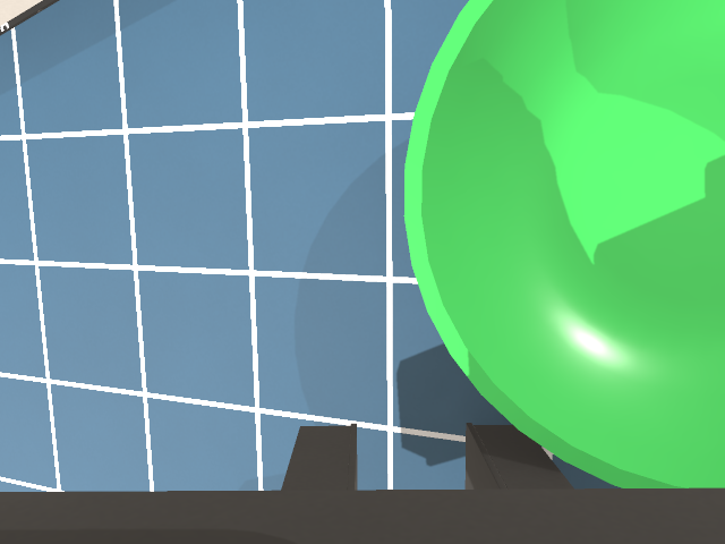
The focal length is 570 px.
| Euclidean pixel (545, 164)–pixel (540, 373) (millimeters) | 38 |
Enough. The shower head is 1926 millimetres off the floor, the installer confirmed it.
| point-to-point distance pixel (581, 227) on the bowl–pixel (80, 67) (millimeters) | 126 |
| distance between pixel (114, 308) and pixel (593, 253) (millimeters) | 119 |
